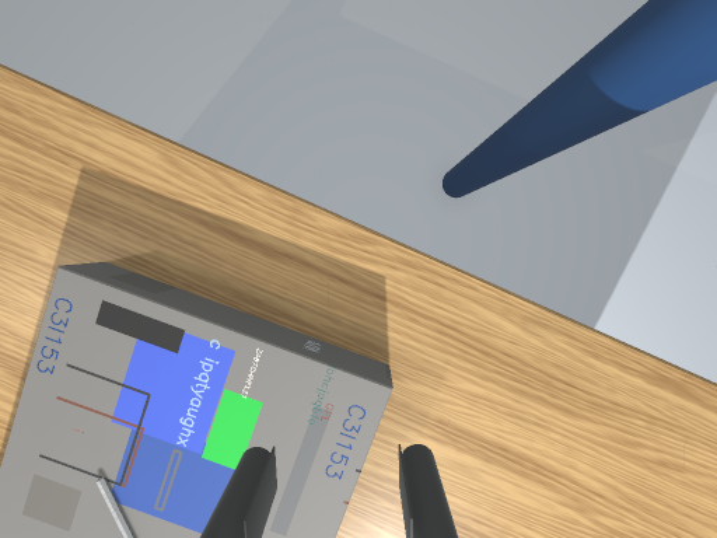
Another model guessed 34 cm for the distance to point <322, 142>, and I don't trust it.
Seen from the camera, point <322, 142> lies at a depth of 112.6 cm.
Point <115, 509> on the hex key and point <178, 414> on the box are 6.5 cm apart.
